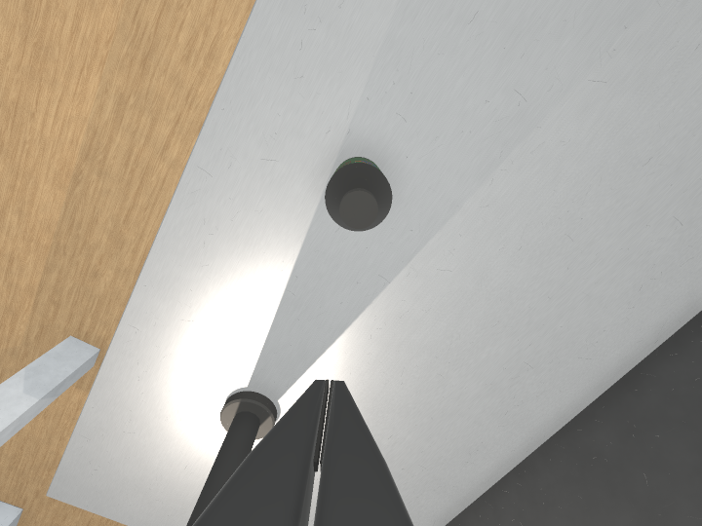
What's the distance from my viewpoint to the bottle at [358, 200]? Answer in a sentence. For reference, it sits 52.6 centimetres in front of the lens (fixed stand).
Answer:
The camera is 52.6 centimetres from the bottle at [358, 200].
